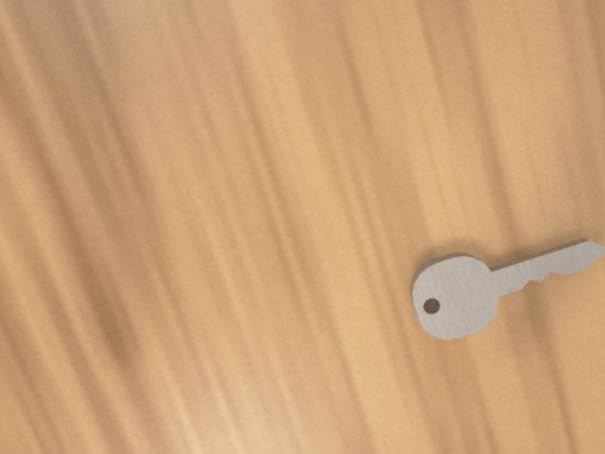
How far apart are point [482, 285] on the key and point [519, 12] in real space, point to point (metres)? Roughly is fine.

0.06 m or so.

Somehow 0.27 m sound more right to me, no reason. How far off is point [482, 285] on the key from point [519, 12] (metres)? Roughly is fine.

I get 0.06 m.

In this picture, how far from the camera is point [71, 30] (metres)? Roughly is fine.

Estimated at 0.12 m.

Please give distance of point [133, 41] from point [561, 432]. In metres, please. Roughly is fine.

That's roughly 0.14 m.

